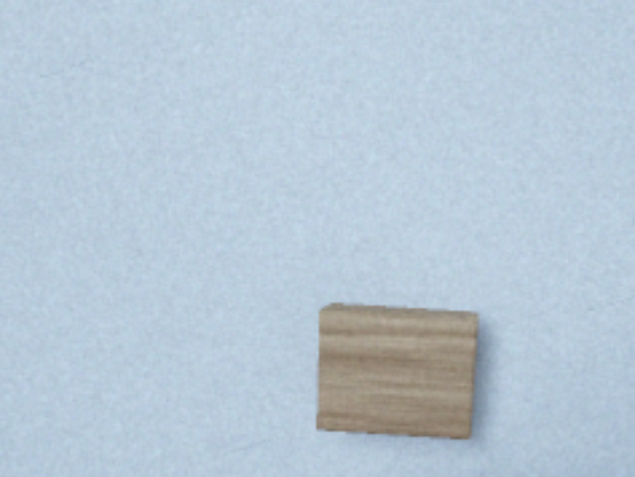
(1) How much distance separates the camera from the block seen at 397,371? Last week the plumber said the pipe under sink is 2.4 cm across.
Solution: About 26.2 cm
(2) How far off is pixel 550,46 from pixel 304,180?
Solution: About 12.4 cm
